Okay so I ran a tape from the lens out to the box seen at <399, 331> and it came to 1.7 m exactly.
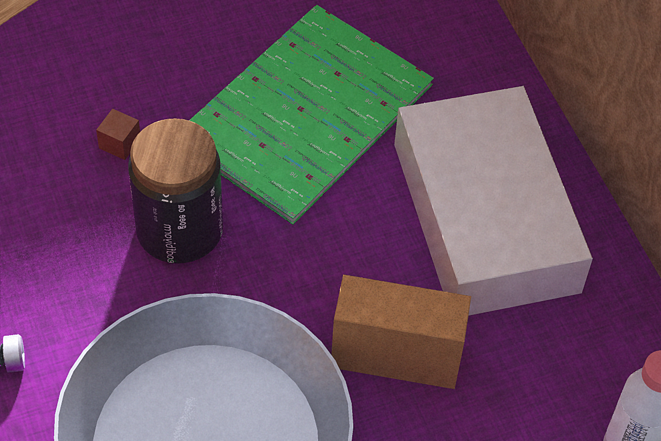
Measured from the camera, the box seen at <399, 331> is 1.7 m away.
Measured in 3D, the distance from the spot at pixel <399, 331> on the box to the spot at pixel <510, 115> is 0.4 m.
